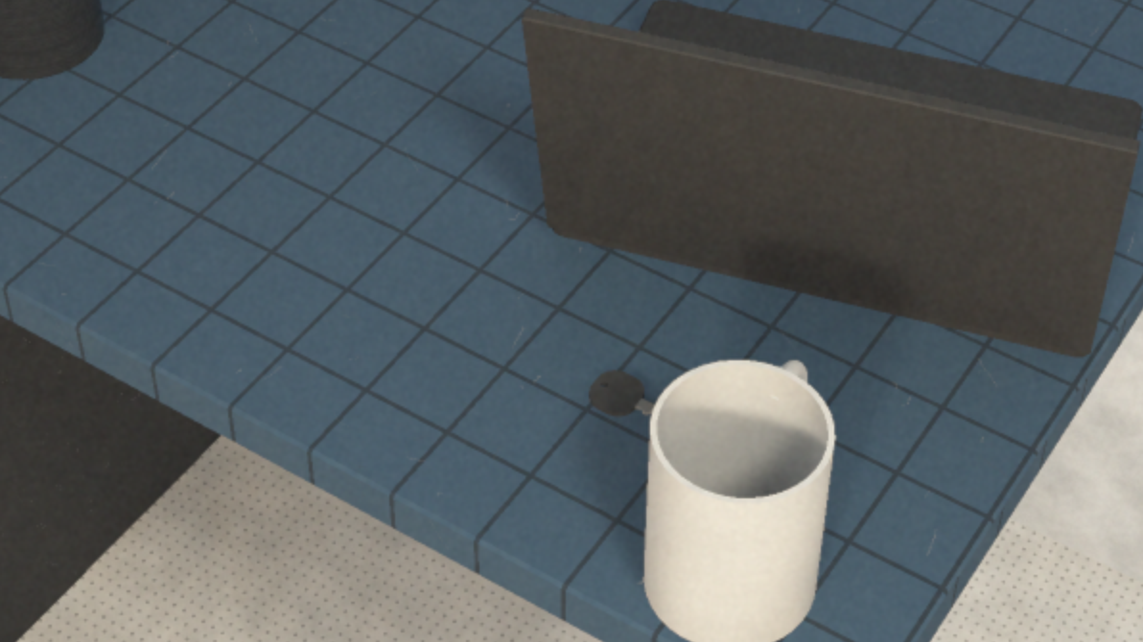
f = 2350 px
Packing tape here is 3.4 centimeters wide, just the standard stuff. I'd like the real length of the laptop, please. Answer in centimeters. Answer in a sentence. Along its longest axis, the laptop measures 31 cm.
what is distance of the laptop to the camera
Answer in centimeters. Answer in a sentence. The z-distance from the camera to the laptop is 120.6 cm.
